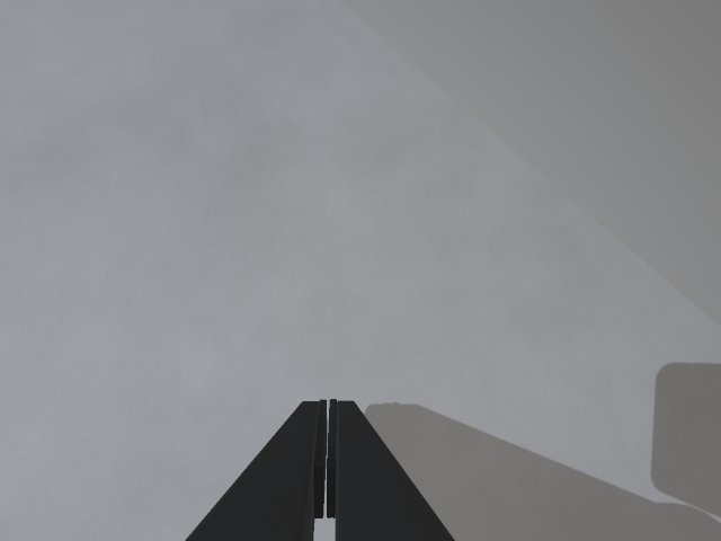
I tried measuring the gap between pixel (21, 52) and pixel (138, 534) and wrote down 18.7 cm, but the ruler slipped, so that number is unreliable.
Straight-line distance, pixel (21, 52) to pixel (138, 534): 16.9 cm.
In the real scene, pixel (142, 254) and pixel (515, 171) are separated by 14.4 cm, point to point.
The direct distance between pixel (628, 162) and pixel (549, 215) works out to 156.7 cm.
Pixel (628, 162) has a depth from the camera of 145.6 cm.
